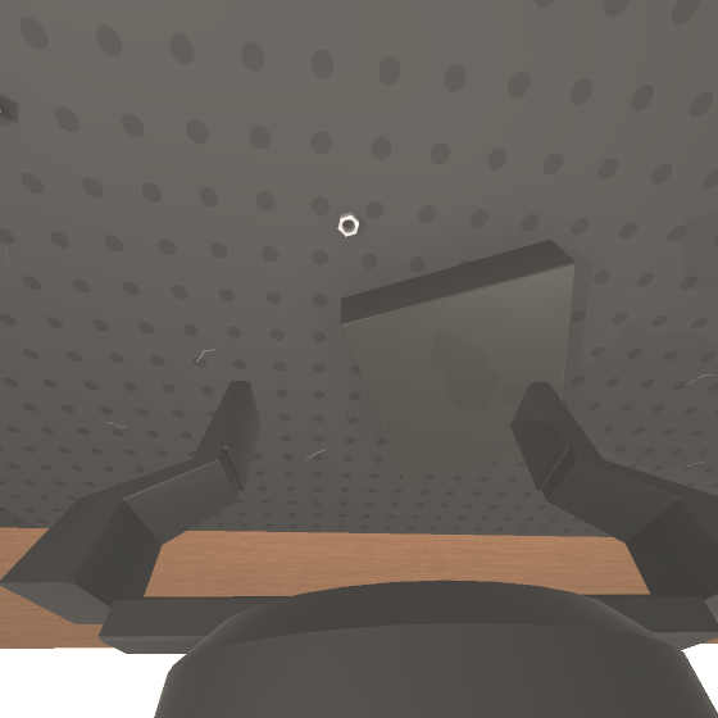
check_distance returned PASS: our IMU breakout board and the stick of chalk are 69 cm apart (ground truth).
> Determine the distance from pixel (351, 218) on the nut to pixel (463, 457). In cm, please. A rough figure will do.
The distance is about 19 cm.
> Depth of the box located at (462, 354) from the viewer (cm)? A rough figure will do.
Somewhere near 20 cm.
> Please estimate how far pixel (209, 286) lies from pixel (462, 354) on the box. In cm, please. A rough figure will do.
~15 cm
